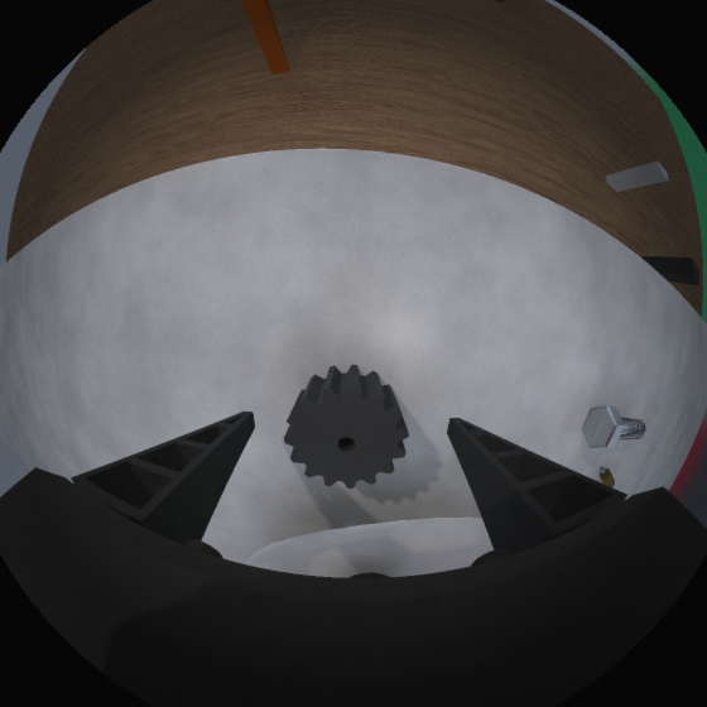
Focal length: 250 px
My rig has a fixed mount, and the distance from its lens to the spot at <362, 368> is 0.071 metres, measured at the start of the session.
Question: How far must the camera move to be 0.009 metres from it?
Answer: 0.062 metres

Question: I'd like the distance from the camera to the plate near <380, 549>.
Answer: 0.089 metres

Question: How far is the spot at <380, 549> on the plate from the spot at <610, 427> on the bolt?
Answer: 0.113 metres

